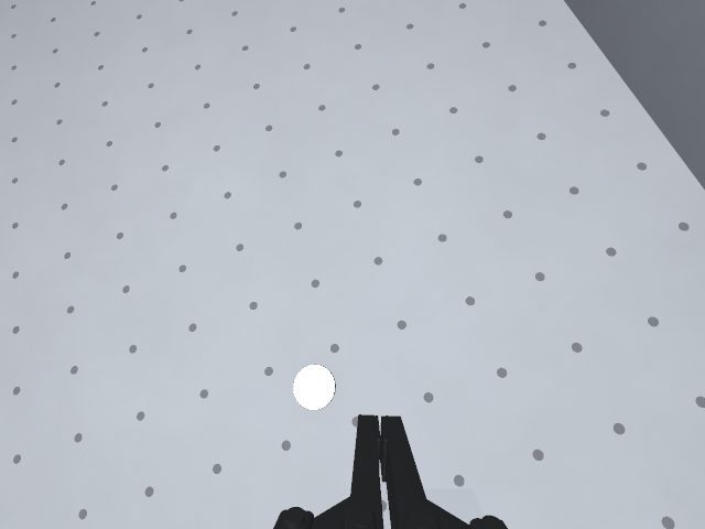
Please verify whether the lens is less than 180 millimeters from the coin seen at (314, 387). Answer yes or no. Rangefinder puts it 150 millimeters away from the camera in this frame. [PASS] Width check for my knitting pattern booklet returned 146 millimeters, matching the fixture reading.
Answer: yes
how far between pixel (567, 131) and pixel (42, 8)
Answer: 346 millimeters
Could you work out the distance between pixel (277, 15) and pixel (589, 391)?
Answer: 250 millimeters
